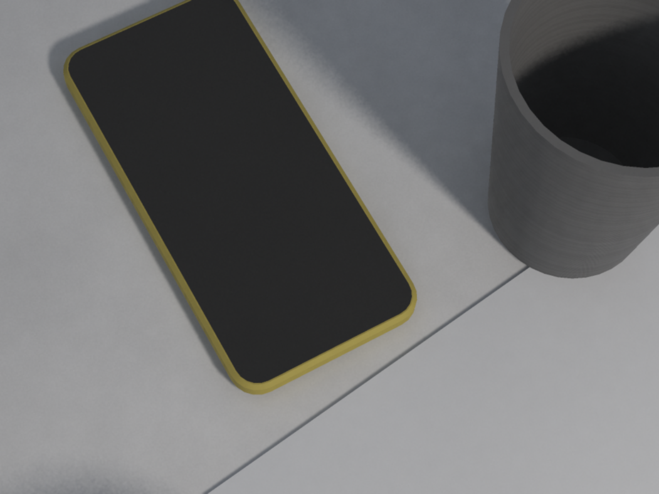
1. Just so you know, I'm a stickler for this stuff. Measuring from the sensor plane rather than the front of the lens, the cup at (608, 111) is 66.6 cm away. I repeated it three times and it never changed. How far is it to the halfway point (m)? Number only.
0.333
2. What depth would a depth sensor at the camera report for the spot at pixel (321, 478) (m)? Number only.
0.628
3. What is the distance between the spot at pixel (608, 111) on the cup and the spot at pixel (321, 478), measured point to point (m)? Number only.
0.187
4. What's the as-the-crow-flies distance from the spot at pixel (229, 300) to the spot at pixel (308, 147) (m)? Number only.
0.075
